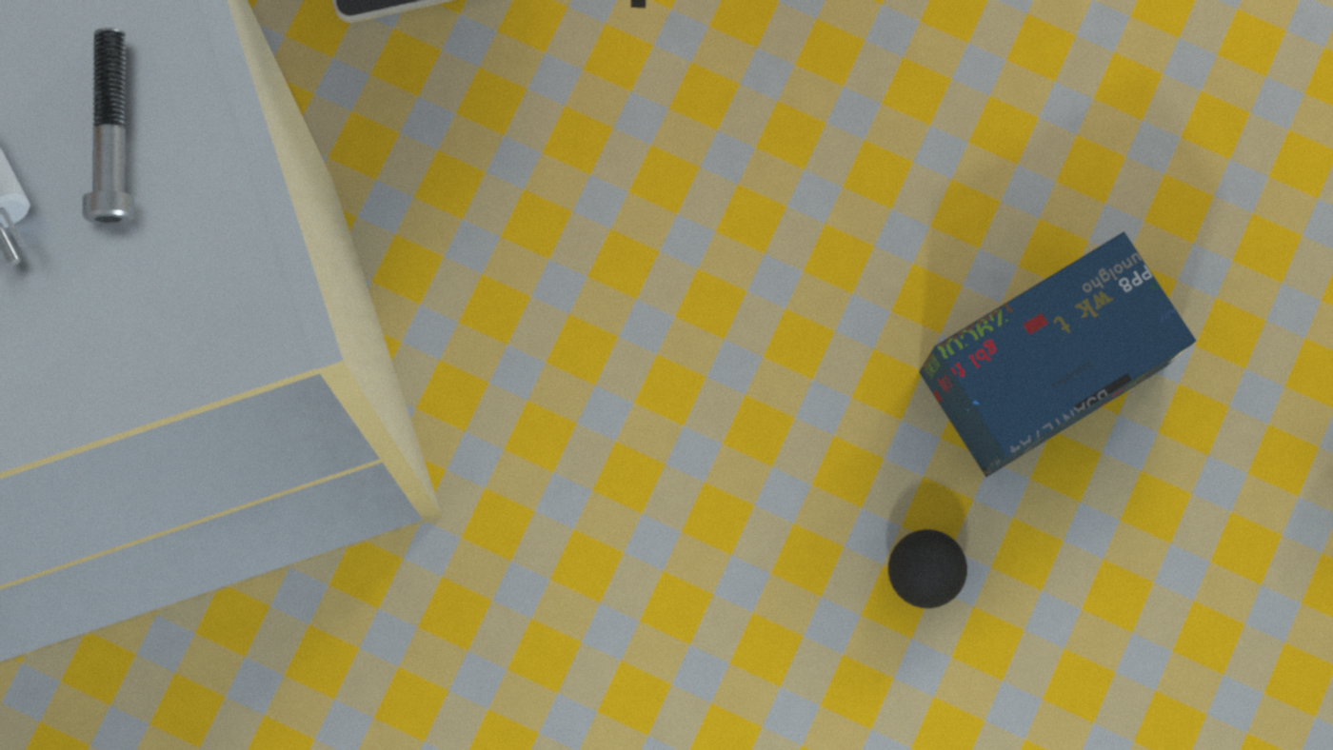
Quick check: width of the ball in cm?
4.2 cm
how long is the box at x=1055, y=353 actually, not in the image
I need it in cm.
13.3 cm
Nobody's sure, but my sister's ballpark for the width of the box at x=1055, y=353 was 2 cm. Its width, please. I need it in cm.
7.3 cm
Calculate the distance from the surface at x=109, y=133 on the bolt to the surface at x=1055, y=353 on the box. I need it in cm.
56.9 cm
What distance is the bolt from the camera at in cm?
88.1 cm
